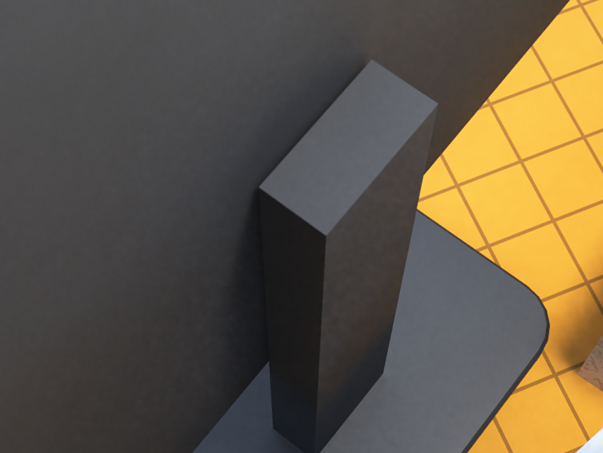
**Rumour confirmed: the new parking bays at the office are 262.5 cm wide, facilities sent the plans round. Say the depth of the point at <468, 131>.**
70.7 cm

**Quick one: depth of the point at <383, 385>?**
64 cm

